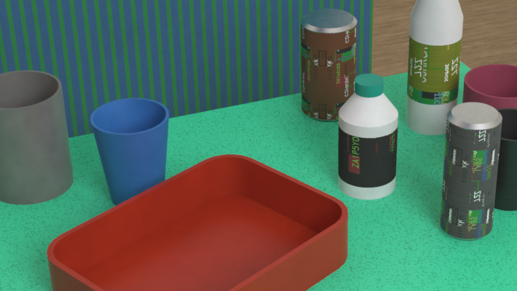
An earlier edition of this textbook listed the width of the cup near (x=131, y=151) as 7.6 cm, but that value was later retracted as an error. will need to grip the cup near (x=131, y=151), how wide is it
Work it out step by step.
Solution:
Depth ≈ 116.1 cm
Edge pixels: (99, 157), (167, 139)
Span in pixels = √((167 − 99)² + (157 − 139)²) = 70 px
Focal length ≈ 1130 px
True span = depth × span in pixels ÷ focal length = 116.1 × 70 ÷ 1130 = 7.2 cm
